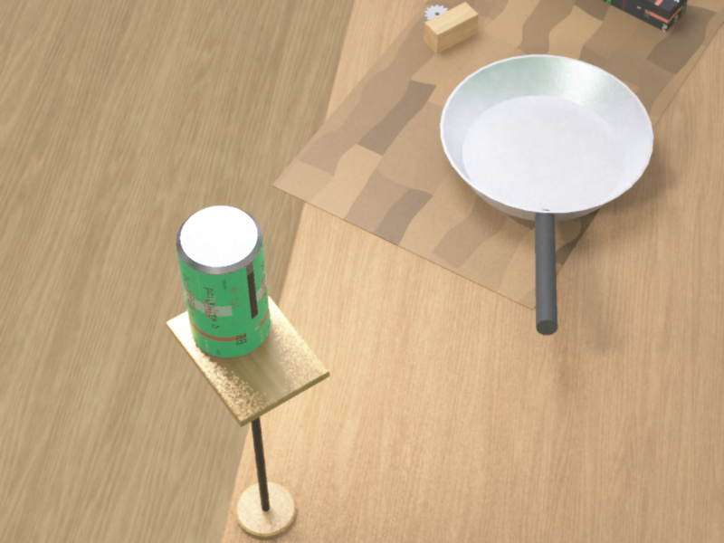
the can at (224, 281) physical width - 2.5 in.
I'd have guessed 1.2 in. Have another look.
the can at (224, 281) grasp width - 2.5 in.
